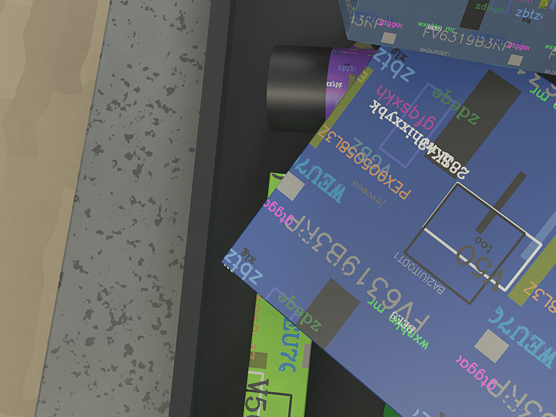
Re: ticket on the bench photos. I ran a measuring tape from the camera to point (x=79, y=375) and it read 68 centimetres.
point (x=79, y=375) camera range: 68 centimetres.
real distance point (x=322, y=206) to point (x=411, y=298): 7.7 centimetres.
